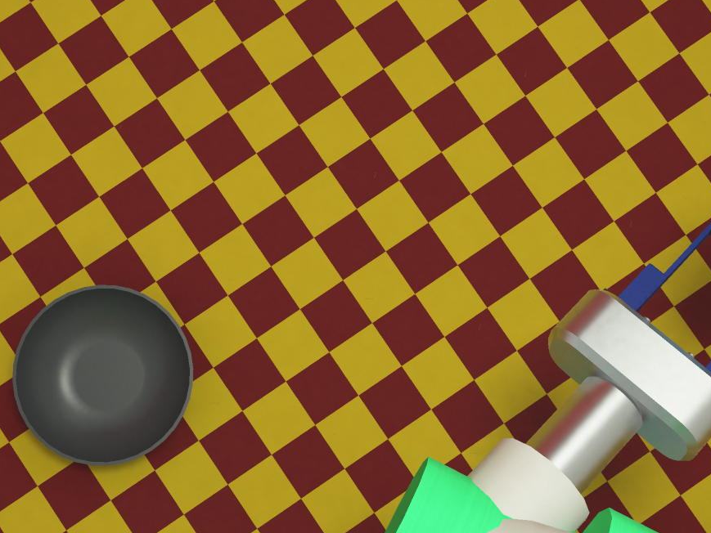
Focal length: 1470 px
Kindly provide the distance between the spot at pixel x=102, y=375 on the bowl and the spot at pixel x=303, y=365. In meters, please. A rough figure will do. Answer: 0.18
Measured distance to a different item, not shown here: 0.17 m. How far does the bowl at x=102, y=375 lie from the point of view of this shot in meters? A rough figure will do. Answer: 1.3
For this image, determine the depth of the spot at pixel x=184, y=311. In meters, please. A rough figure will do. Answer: 1.31
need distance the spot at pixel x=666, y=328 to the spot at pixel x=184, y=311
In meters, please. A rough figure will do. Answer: 0.43
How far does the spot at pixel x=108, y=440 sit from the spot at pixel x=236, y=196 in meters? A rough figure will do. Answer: 0.24
